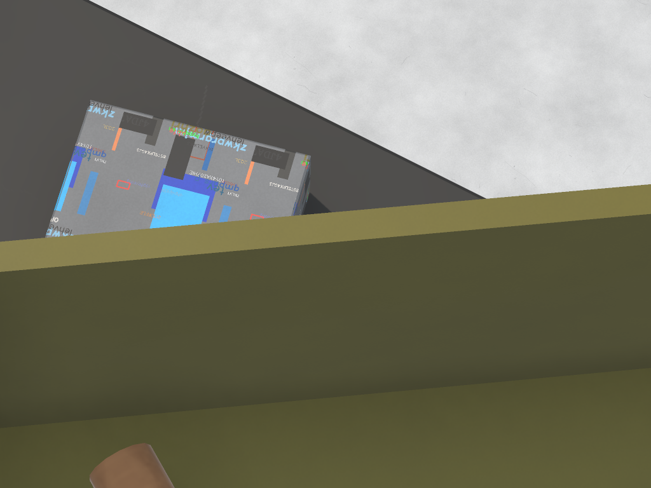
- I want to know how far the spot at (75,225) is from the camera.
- 86.4 cm
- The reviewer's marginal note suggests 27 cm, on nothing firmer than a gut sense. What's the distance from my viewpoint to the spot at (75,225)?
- 86.4 cm
